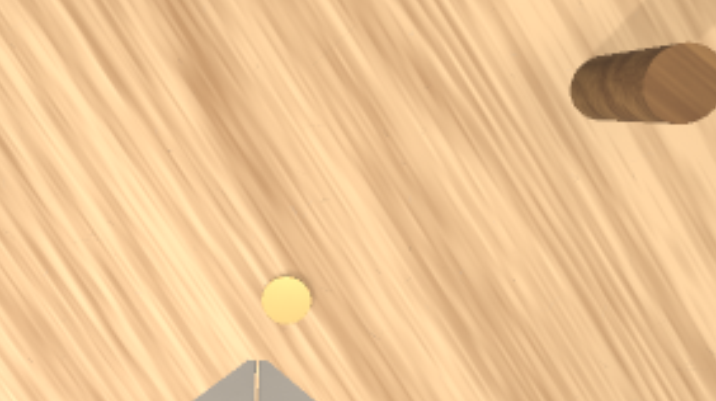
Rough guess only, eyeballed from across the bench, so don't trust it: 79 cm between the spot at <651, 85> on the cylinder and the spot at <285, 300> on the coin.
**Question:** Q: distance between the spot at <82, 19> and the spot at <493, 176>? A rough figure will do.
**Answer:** 19 cm

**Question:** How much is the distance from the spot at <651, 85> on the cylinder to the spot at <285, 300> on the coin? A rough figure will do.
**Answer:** 16 cm

